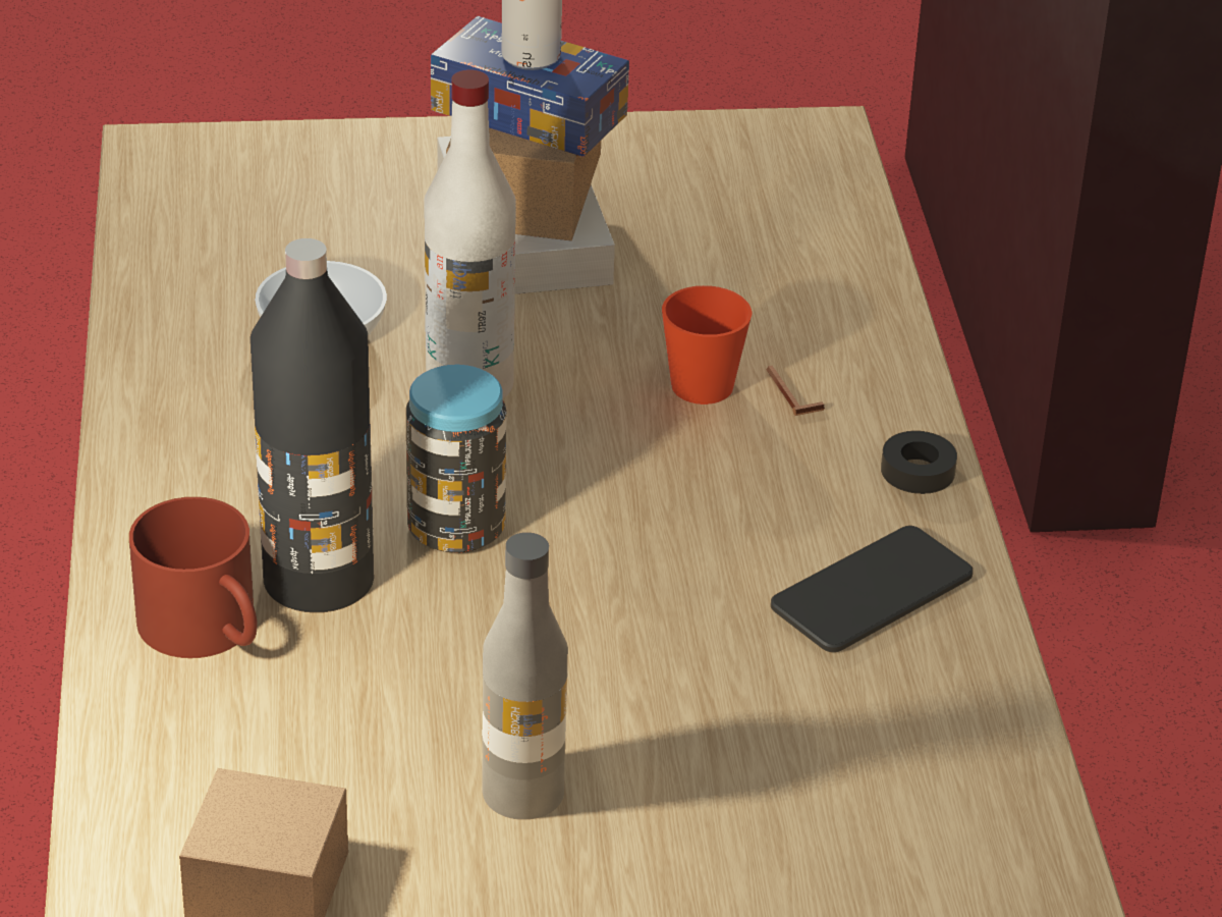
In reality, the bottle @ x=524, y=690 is 0.06 m wide.
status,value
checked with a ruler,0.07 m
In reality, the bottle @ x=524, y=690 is 0.07 m wide.
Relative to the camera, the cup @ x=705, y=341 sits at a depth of 2.97 m.
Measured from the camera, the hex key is 3.04 m away.
